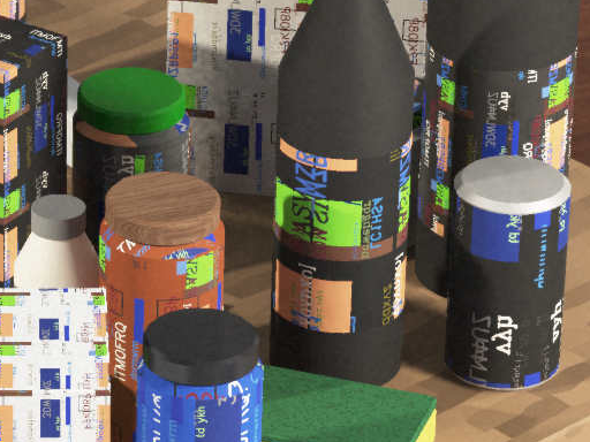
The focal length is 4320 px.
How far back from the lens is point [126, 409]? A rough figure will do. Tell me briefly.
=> Roughly 2.4 m from the viewpoint.
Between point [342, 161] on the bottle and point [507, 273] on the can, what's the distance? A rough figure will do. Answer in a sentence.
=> The distance is about 0.1 m.
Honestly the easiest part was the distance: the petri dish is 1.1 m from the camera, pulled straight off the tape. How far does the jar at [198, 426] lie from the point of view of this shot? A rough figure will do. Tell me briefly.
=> 2.2 m from the camera.
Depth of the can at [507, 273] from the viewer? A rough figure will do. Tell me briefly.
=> 2.4 m, roughly.
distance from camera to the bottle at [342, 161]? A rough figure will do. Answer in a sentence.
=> That's 2.4 m.
